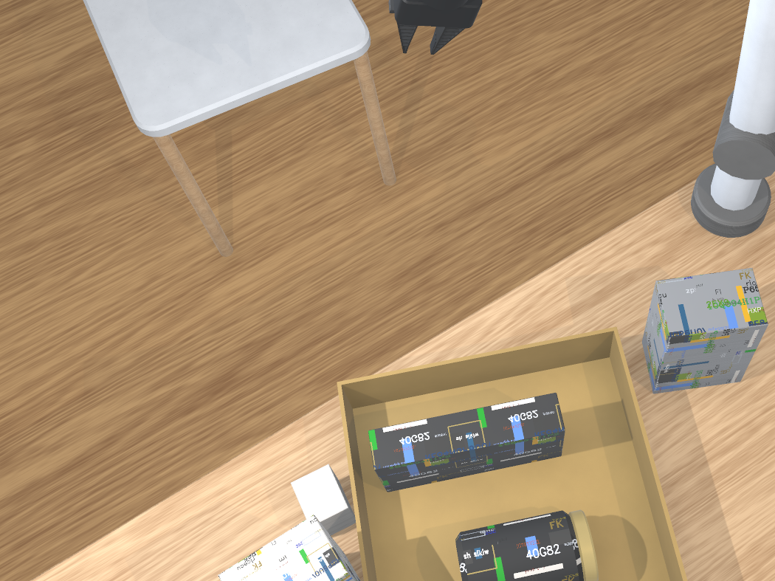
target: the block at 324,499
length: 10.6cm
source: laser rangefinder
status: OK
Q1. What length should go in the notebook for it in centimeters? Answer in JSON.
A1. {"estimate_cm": 10.6}

